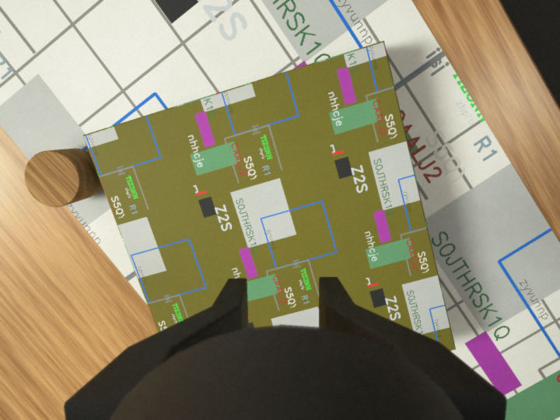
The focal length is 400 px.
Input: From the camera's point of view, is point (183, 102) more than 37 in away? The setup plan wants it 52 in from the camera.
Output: Nope.
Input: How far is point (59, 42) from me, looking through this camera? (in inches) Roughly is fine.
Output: 9
